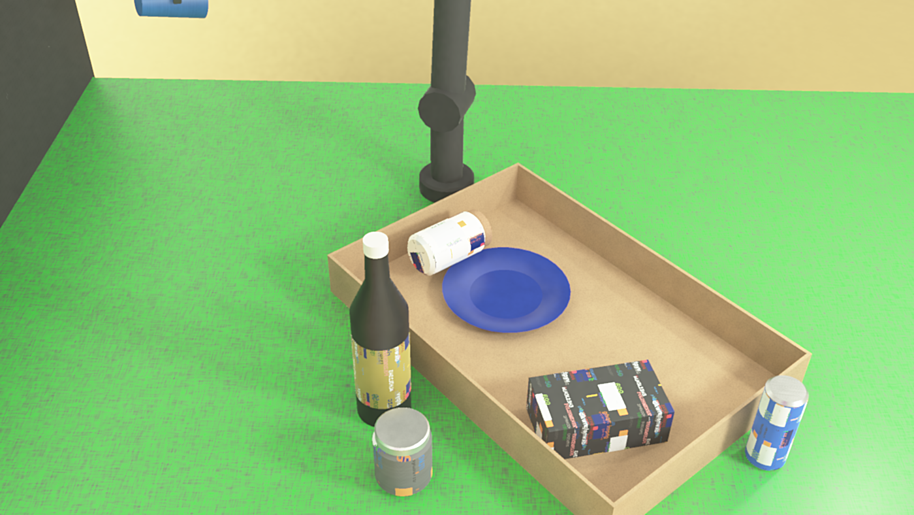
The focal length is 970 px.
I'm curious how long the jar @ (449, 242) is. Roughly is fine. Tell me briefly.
Probably 14 cm.
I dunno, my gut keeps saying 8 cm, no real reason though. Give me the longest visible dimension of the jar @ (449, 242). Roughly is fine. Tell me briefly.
14 cm, roughly.
